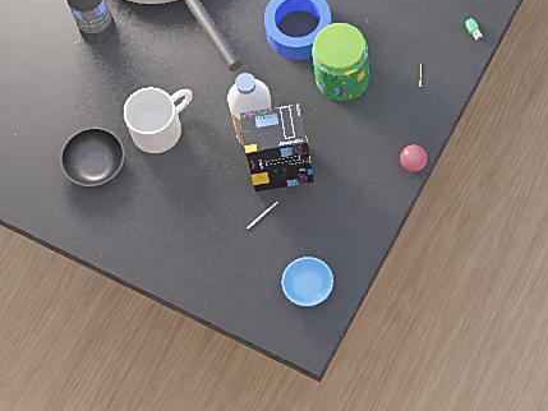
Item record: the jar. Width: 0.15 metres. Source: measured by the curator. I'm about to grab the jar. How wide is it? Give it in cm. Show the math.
True size ~ 15.0 cm (as stated)
No estimate is needed, so the answer is 15.0 cm.
